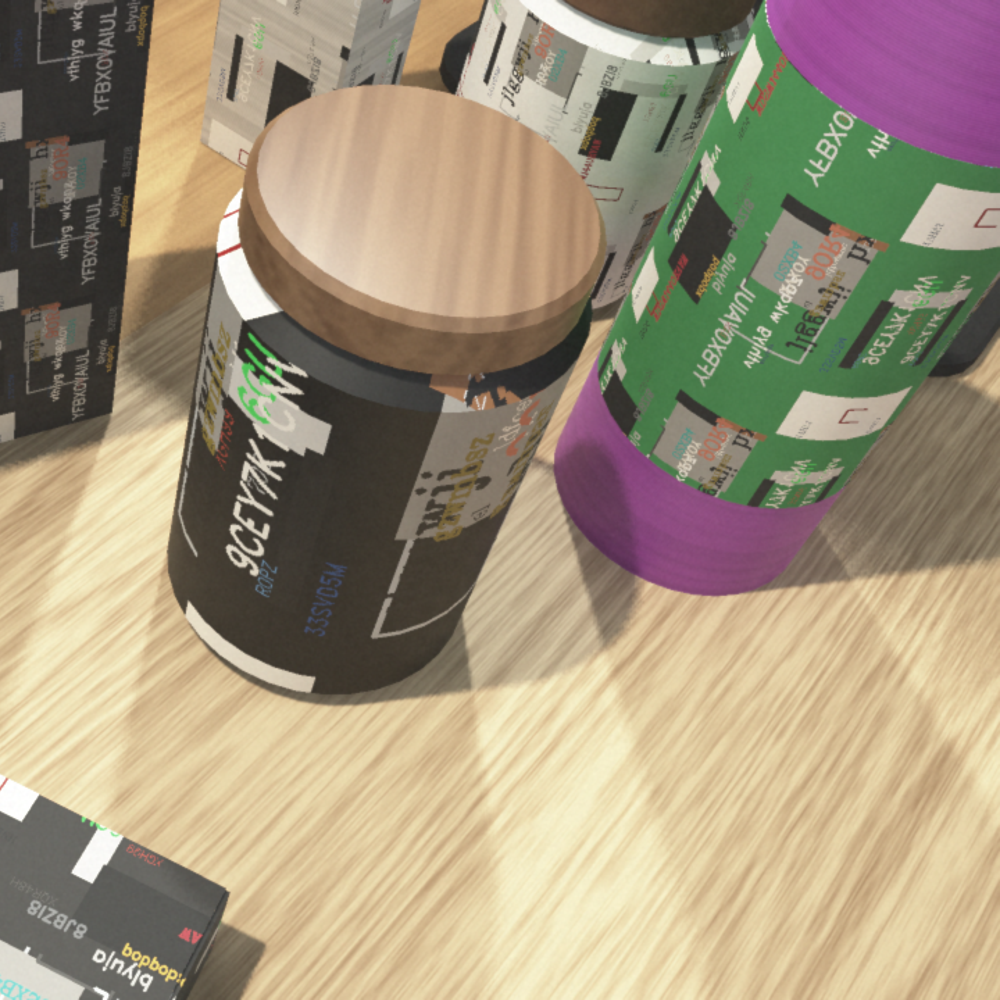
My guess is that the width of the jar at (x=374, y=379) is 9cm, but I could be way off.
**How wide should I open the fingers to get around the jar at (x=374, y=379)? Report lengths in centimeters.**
7.4cm

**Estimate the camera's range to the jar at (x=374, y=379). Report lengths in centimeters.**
26.9cm

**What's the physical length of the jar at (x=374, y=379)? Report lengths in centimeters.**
14.2cm

